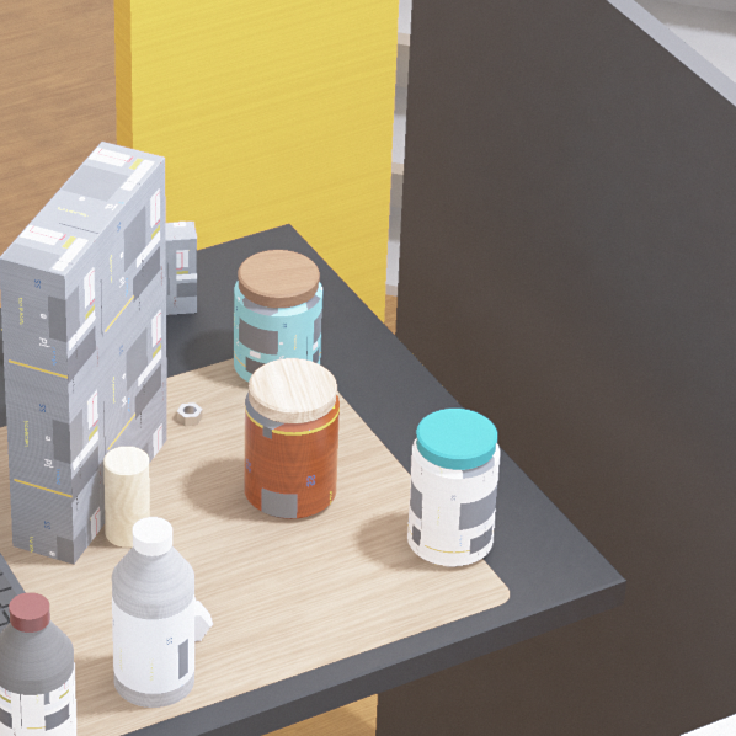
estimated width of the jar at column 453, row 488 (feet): 0.2
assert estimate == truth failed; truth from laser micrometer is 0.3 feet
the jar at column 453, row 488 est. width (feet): 0.3
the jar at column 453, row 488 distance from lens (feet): 10.3
